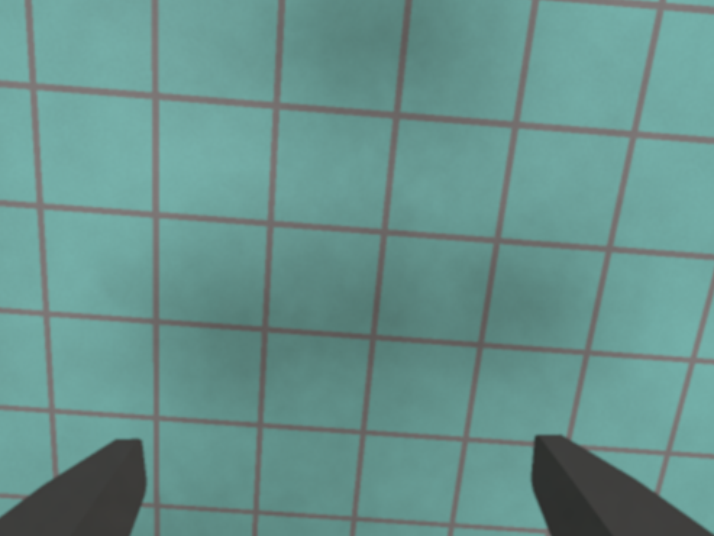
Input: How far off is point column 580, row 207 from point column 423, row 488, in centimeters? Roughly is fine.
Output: About 12 cm.
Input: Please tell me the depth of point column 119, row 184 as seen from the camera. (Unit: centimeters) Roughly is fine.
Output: About 20 cm.
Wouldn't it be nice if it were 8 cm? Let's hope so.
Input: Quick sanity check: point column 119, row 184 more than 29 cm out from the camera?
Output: No.
